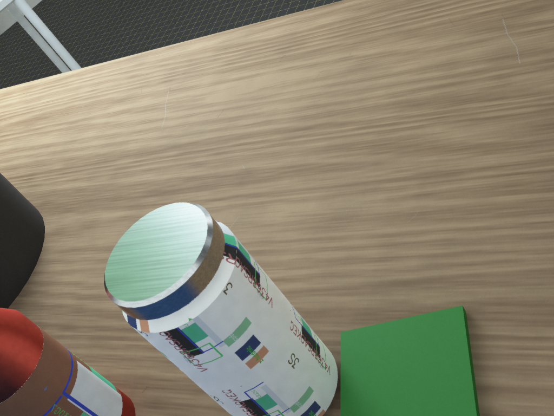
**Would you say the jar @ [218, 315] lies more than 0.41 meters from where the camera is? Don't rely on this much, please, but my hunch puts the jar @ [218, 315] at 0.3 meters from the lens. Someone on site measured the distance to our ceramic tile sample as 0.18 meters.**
No

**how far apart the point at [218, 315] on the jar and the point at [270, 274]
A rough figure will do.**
0.18 meters

